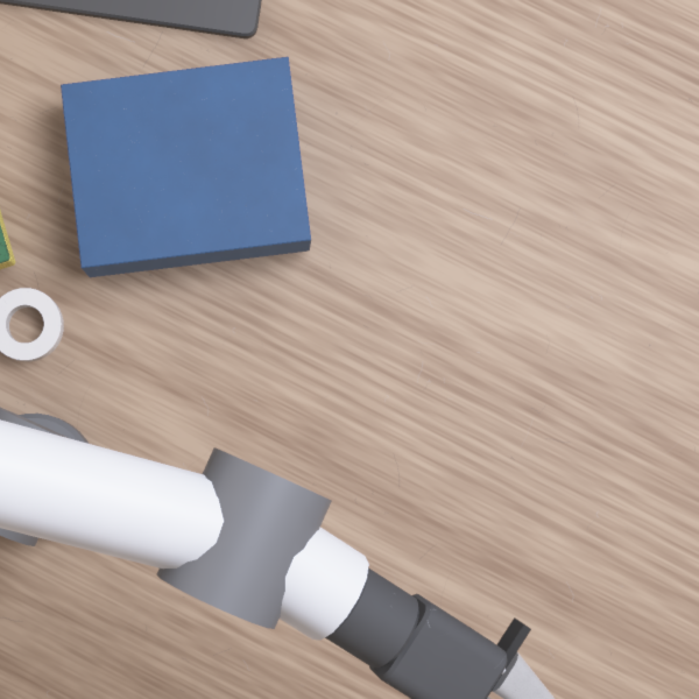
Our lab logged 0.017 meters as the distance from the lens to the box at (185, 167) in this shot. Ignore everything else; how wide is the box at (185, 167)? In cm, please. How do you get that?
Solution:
0.017 meters can't be right, so I'll go by the picture.
Depth ≈ 133.4 cm
Edge pixels: (71, 181), (299, 153)
Apparent size = sqrt((299 - 71)^2 + (181 - 153)^2) = 230 px
Focal length ≈ 1660 px
Real size = depth * apparent size / focal length = 133.4 * 230 / 1660 = 18.5 cm
